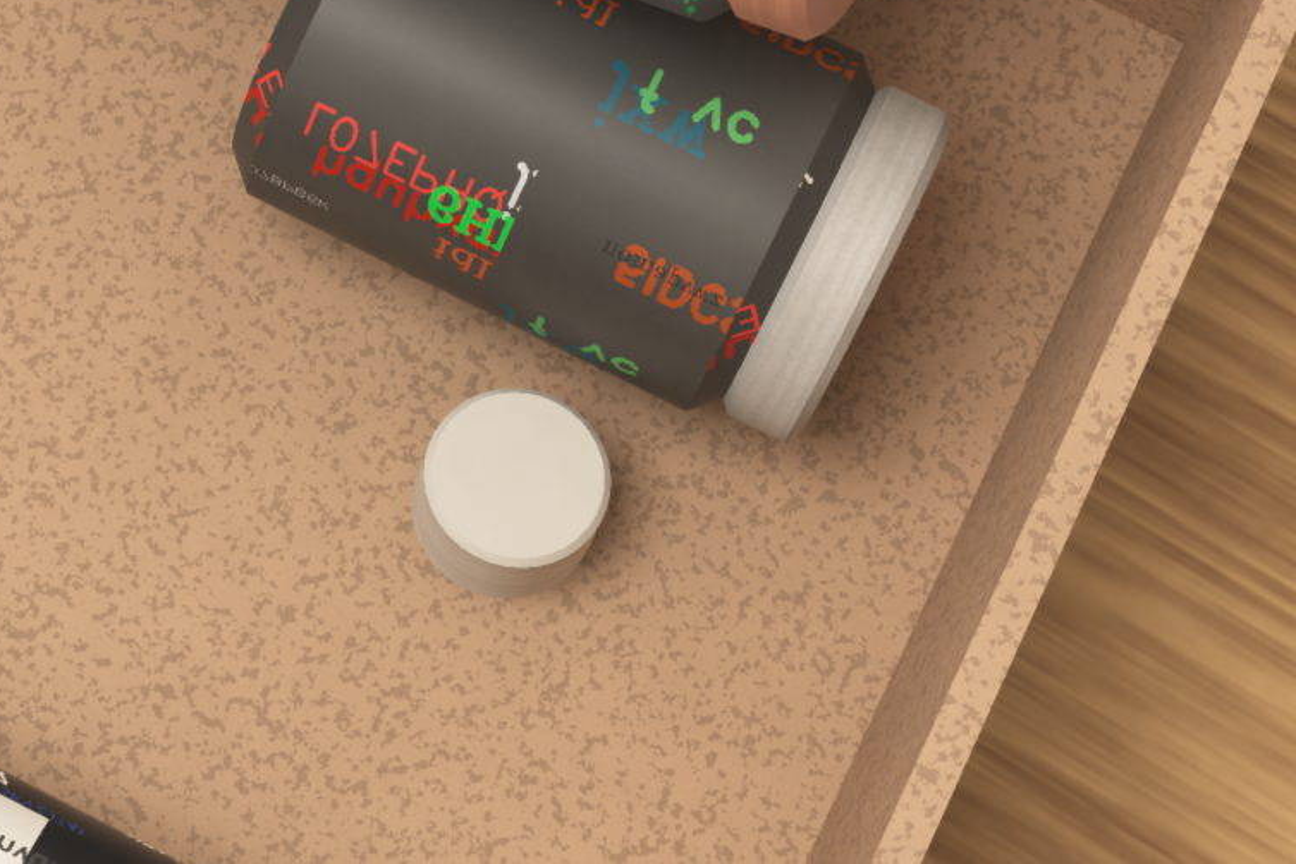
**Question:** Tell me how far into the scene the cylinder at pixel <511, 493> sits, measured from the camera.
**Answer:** 824 mm

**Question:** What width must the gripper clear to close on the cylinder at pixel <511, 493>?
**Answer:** 33 mm

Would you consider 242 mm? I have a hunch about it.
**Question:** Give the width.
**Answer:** 33 mm

